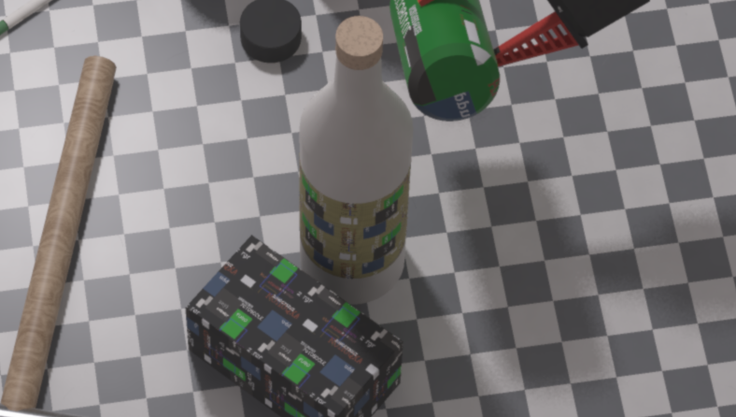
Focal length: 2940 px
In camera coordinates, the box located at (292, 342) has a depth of 202 cm.
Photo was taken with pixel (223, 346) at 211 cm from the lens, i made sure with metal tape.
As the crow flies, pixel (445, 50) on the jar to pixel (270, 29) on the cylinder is 27 cm.
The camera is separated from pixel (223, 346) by 211 cm.
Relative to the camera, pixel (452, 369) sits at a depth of 216 cm.
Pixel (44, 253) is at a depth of 217 cm.
